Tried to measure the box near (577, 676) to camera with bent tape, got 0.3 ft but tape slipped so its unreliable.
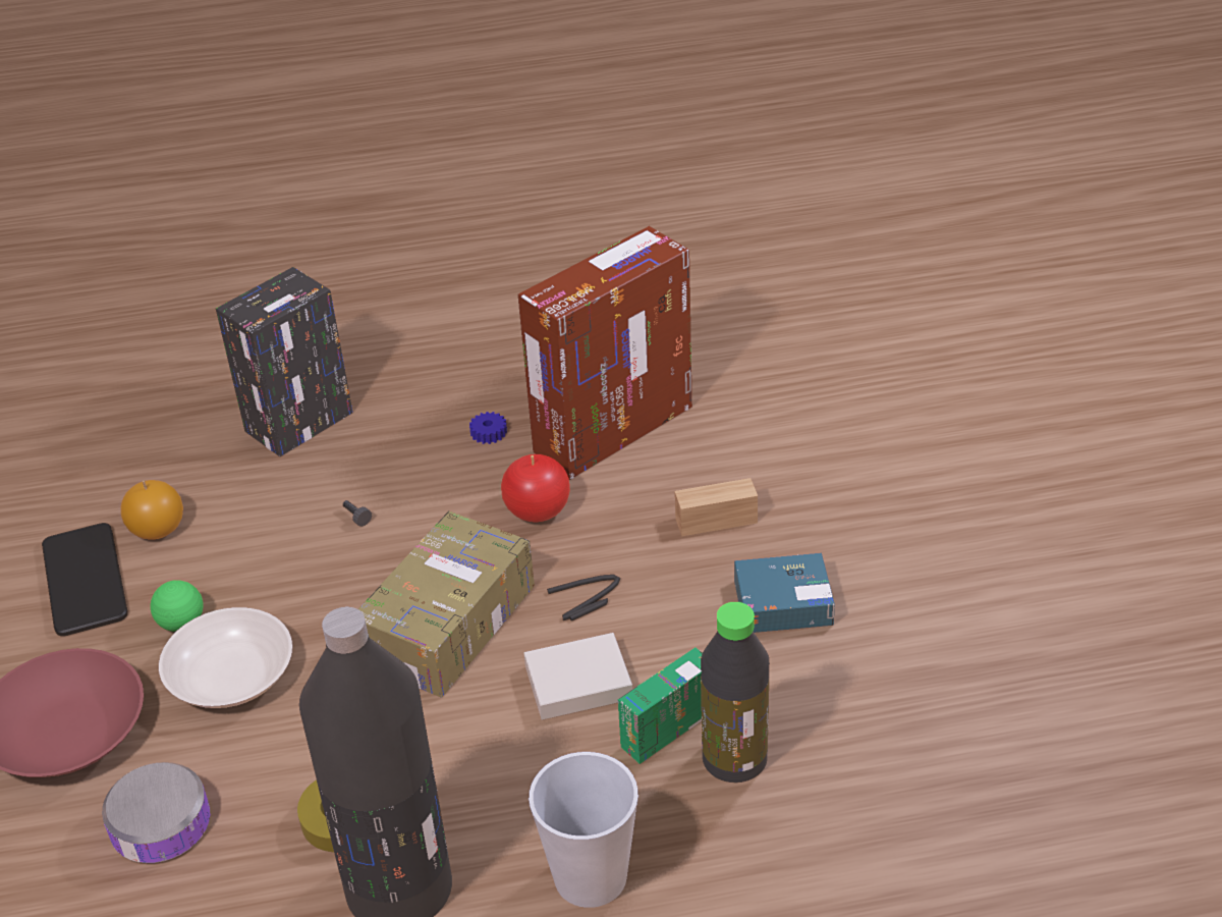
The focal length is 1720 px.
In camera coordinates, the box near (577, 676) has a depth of 5.1 ft.
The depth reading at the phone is 5.6 ft.
